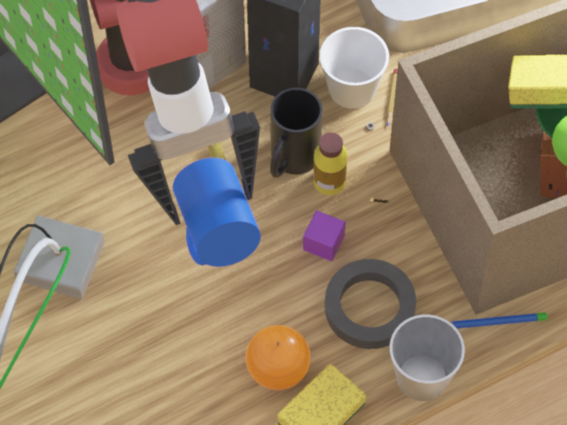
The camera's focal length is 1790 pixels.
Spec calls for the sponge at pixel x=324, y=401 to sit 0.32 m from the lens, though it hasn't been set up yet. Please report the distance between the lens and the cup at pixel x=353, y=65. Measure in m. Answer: Approximately 2.42 m.
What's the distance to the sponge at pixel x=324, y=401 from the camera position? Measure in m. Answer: Looks like 2.17 m.
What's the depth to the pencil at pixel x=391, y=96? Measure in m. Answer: I'd say 2.4 m.
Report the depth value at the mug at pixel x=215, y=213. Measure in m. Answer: Looks like 1.97 m.
